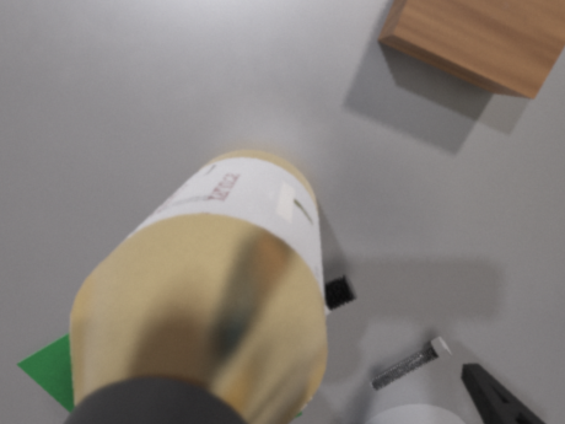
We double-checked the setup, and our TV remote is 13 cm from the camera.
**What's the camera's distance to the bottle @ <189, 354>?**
6.2 cm

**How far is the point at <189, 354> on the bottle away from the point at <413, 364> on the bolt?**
14.6 cm

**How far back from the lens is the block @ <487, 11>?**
11.1 cm

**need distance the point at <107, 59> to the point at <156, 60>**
1.7 cm

